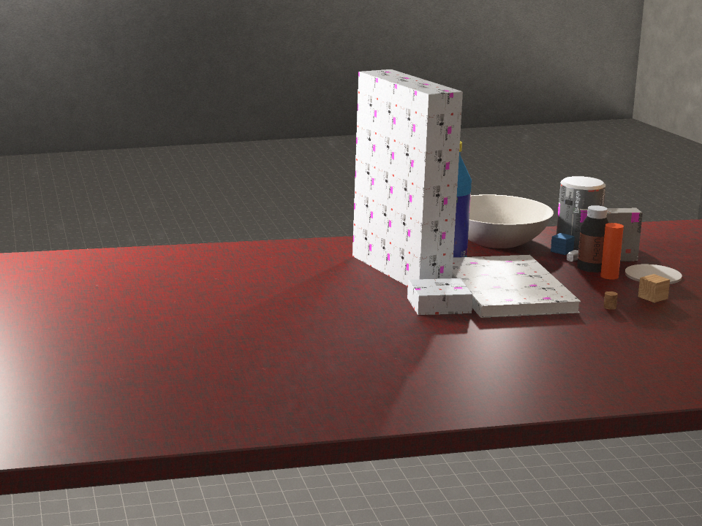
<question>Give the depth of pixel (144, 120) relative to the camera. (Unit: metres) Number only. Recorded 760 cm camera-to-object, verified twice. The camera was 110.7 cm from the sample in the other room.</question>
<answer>7.6</answer>
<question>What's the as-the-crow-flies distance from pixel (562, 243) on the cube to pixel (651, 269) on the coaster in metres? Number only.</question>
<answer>0.21</answer>
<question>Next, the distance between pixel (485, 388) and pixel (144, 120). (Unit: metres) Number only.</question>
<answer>5.57</answer>
